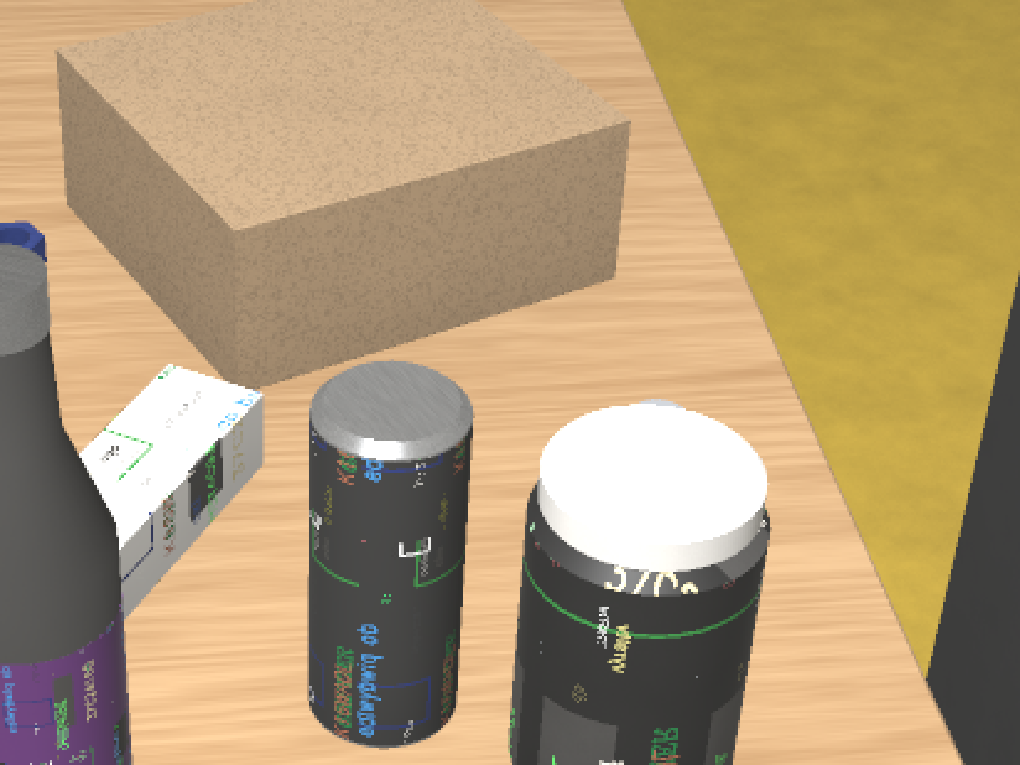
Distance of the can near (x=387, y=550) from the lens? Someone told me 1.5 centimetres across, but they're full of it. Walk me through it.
Physical size ≈ 5.1 cm
Endpoints: (310, 554), (464, 554)
Size in the image = 464 - 310 = 154 px
Focal length ≈ 2400 px
Depth = focal length × physical size / size in the image = 2400 × 5.1 / 154 = 79.5 cm
